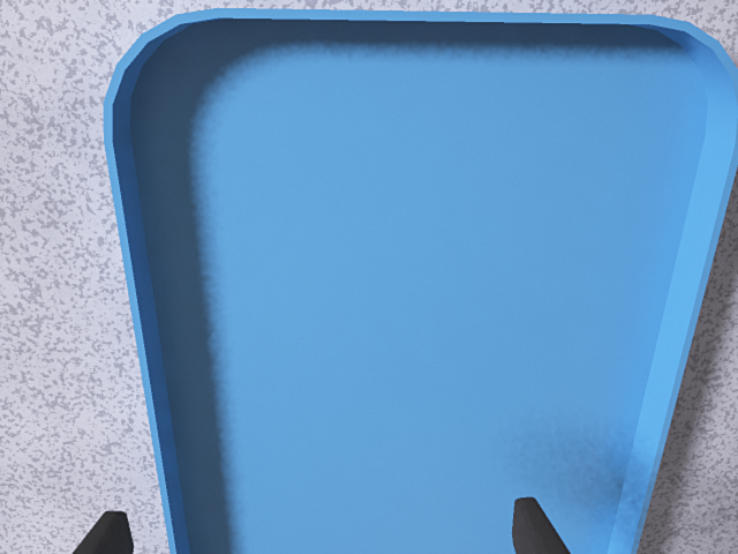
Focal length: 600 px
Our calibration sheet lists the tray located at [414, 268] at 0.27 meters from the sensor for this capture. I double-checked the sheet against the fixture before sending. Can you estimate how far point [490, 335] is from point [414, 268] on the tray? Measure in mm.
52

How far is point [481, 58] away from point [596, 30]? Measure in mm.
46

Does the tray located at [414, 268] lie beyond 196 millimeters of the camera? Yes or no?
Yes.

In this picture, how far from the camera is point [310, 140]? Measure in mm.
245

